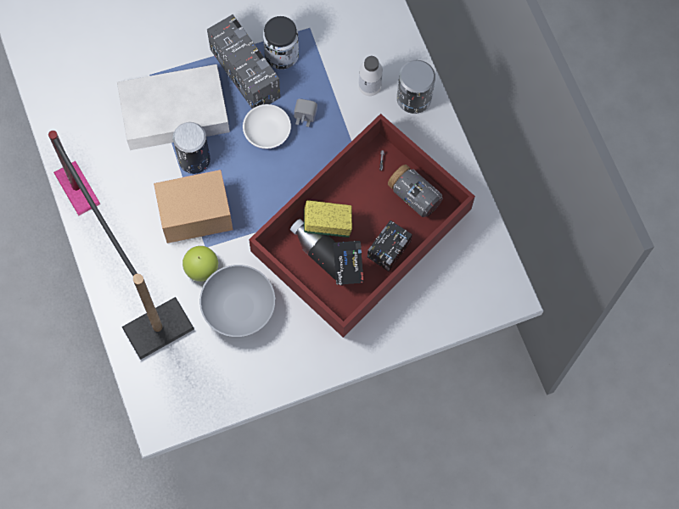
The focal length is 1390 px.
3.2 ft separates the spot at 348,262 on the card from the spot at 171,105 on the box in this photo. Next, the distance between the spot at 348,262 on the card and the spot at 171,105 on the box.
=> 3.2 ft.
